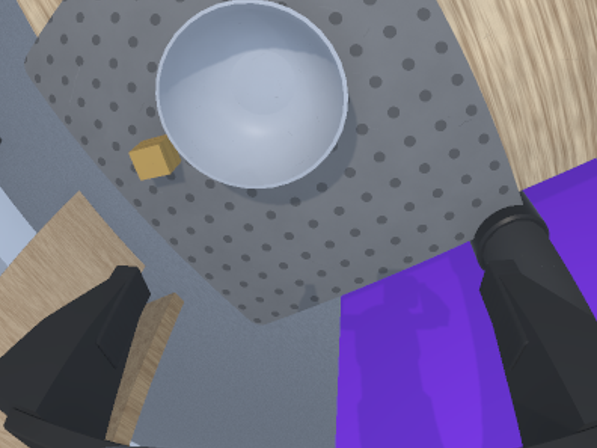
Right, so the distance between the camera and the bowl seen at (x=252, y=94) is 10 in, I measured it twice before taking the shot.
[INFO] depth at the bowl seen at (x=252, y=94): 10 in
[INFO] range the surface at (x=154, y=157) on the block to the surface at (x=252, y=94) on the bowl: 4 in
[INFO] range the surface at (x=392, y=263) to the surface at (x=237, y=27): 10 in
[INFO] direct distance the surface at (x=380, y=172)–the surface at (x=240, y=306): 9 in
